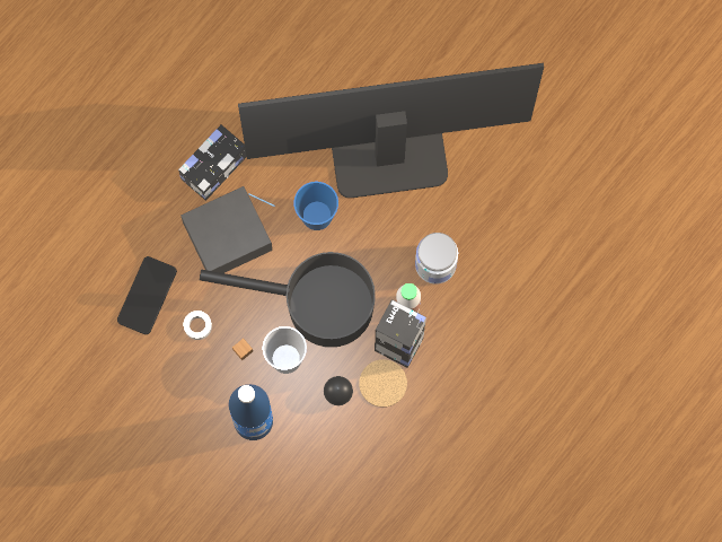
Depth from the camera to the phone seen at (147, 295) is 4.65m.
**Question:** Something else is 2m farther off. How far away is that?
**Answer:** 6.65m.

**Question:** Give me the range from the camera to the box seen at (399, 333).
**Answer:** Roughly 4.43m.

